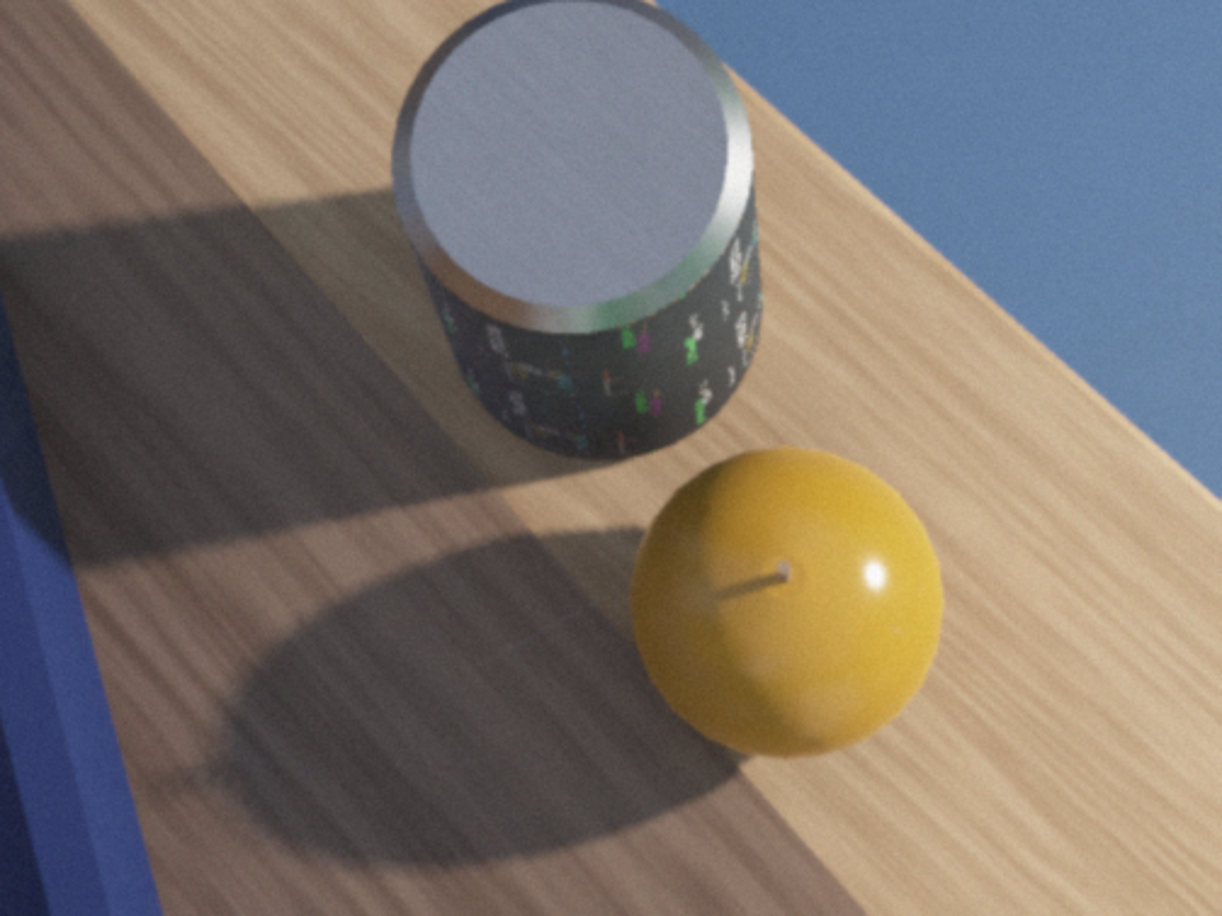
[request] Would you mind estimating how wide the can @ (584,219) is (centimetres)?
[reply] about 6.3 cm
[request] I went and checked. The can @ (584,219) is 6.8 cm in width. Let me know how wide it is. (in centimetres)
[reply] 6.8 cm
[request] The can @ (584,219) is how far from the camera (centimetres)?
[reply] about 80.1 cm
